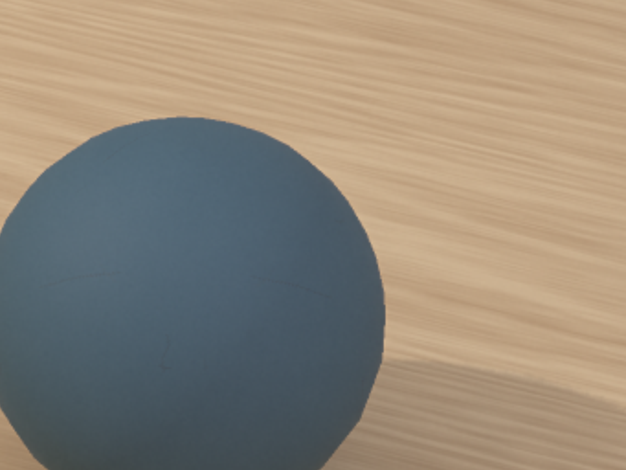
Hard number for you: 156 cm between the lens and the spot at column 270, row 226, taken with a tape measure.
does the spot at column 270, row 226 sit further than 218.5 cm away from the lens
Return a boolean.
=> false
